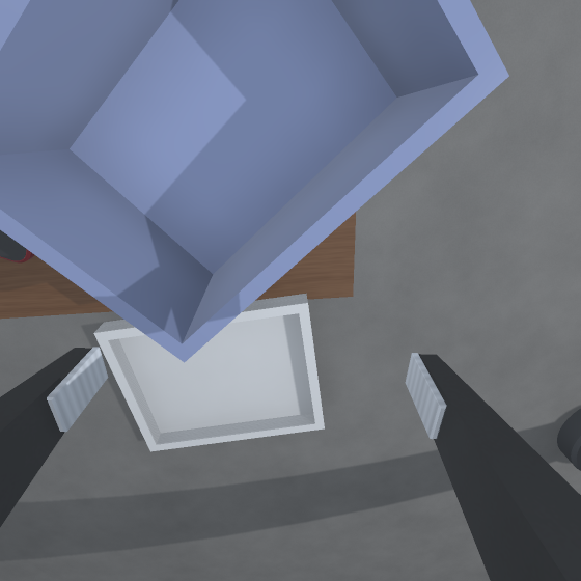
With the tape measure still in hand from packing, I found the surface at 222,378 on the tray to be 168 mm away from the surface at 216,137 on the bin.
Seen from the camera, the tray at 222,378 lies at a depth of 252 mm.
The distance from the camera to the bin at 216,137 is 180 mm.
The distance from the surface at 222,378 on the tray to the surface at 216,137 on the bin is 168 mm.
